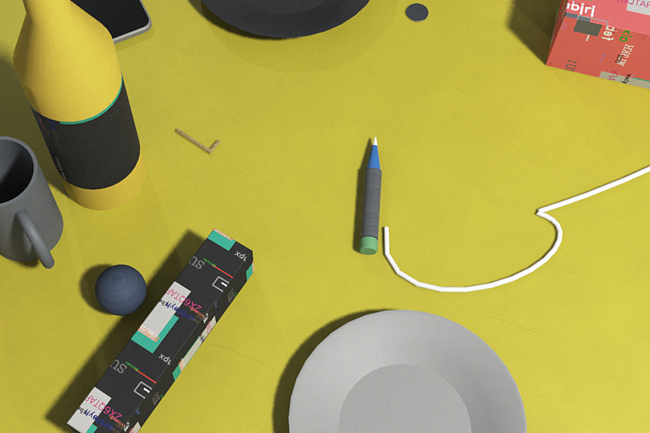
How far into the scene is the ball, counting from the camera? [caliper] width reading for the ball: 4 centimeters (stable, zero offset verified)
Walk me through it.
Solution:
Actual span = 4.0 cm (your figure)
Opposite edges: (95, 289), (146, 289)
Span in pixels = 146 - 95 = 51 px
Focal length: about 1020 px
Distance = focal length * actual span / span in pixels = 1020 * 4.0 / 51 = 80.0 cm
